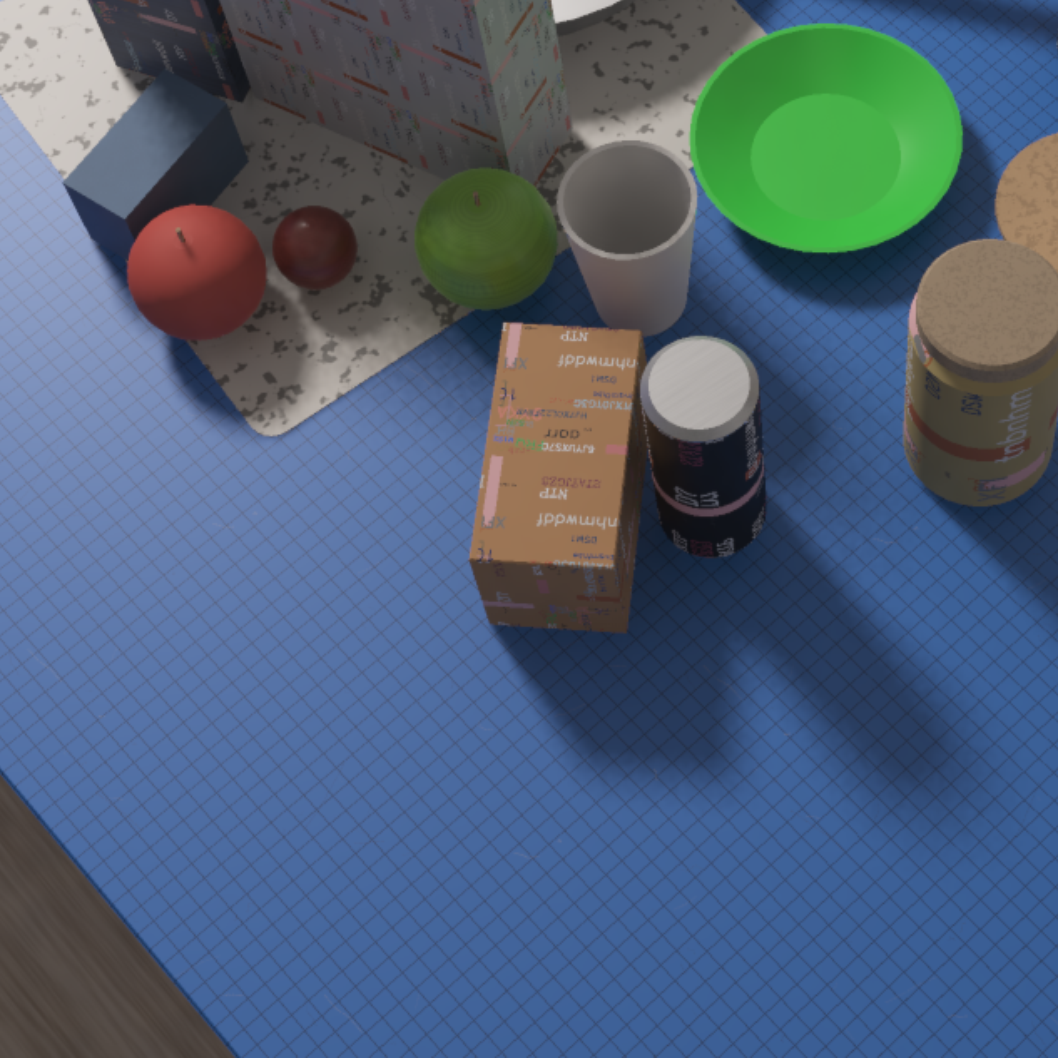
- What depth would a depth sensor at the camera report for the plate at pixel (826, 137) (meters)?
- 1.33 meters.
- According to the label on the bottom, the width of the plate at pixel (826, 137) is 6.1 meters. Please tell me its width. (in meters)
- That 6.1 meters doesn't fit this picture. I'd estimate 0.14 meters.
